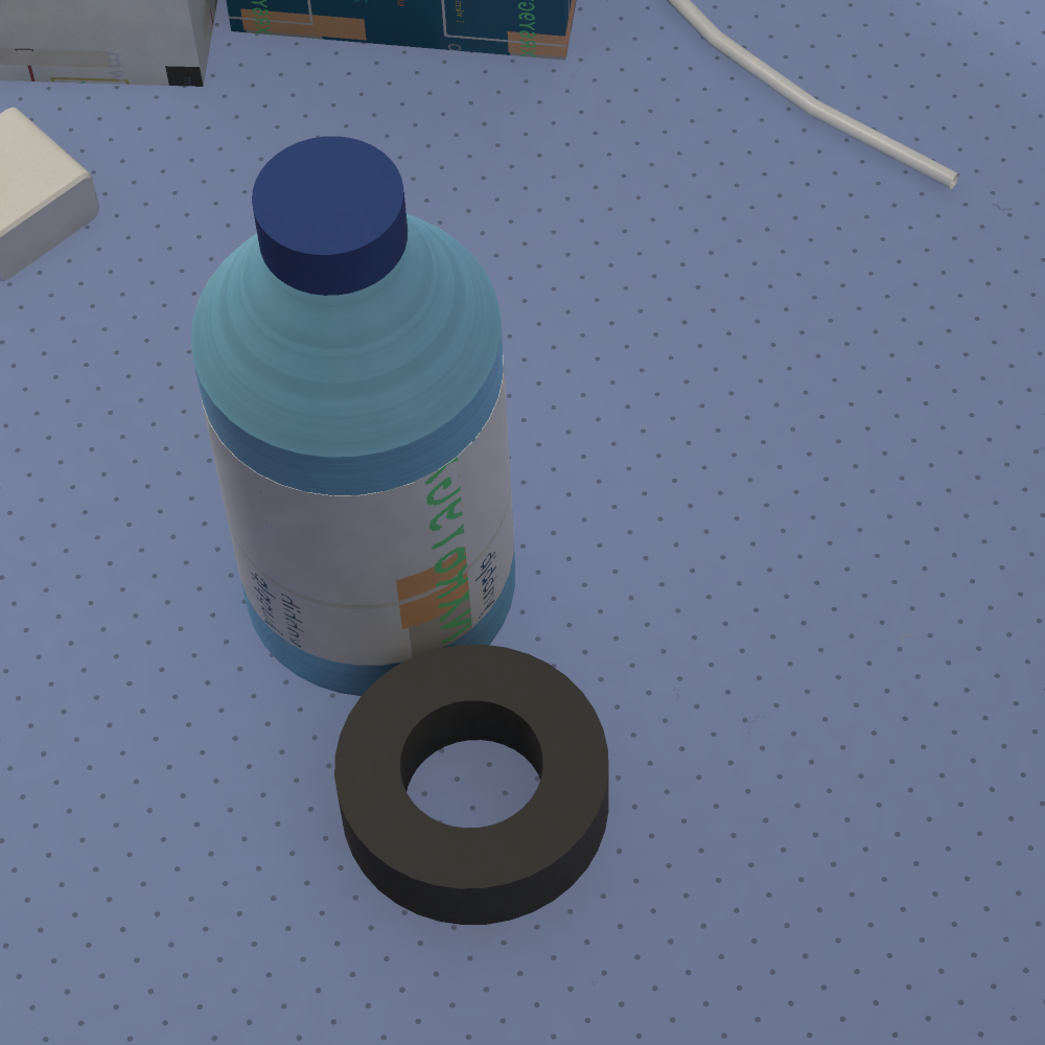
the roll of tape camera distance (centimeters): 61.2
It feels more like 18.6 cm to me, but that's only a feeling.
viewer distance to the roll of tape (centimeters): 61.2
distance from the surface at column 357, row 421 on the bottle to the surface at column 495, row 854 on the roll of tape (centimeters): 10.7
